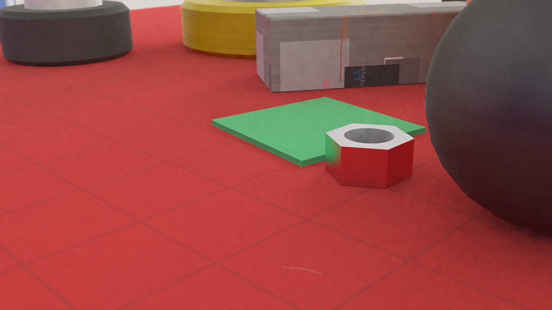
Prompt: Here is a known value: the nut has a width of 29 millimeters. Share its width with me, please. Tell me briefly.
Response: No need to estimate: it's 29 millimeters.

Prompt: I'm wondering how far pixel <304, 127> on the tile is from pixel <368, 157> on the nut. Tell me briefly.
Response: It comes to 63 millimeters.

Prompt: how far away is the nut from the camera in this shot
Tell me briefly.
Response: Depth: 188 millimeters.

